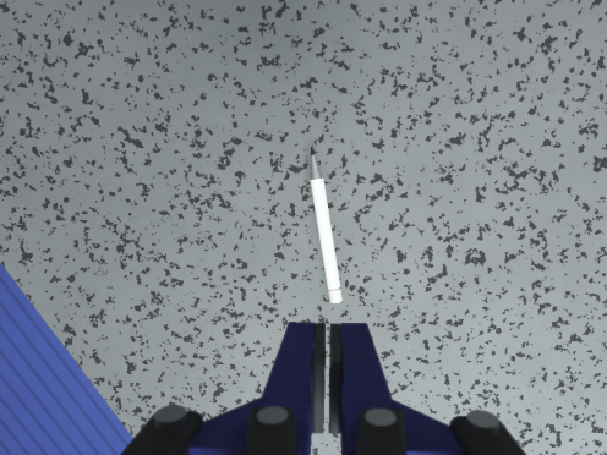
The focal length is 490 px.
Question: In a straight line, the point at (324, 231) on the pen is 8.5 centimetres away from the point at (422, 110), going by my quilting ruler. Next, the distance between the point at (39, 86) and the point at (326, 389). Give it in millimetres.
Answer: 240

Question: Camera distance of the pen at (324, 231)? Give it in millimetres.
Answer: 275

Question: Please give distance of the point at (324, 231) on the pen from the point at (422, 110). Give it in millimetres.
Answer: 85

